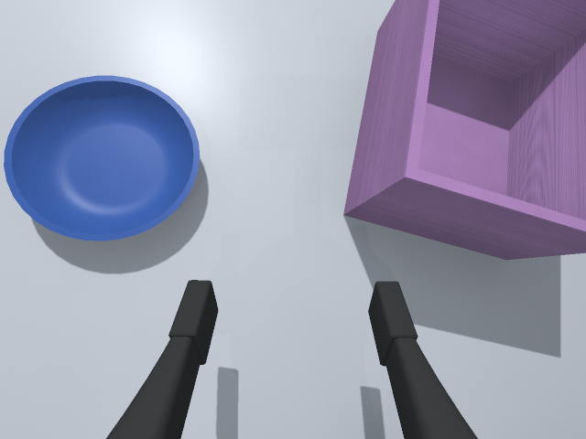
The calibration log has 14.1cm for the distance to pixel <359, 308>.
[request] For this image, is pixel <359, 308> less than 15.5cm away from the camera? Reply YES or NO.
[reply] YES
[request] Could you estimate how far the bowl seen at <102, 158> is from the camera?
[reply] approx. 12.9cm
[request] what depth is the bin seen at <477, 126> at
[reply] approx. 17.4cm
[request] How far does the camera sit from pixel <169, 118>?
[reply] approx. 13.3cm
